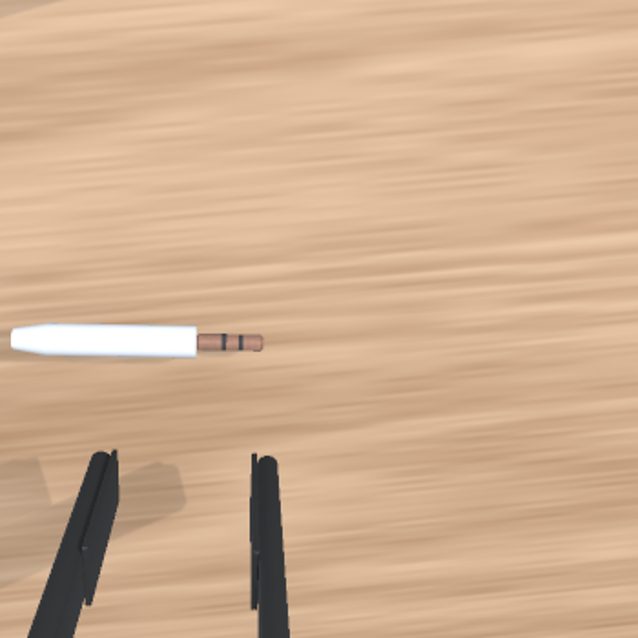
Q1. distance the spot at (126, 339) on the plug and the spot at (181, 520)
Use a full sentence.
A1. A string stretched from the spot at (126, 339) on the plug to the spot at (181, 520) would measure 1.8 inches.

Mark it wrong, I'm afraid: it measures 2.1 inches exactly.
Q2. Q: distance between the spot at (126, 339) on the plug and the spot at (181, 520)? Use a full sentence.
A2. The spot at (126, 339) on the plug and the spot at (181, 520) are 2.1 inches apart.

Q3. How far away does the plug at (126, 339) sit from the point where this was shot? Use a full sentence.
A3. The z-distance from the camera to the plug at (126, 339) is 6.1 inches.

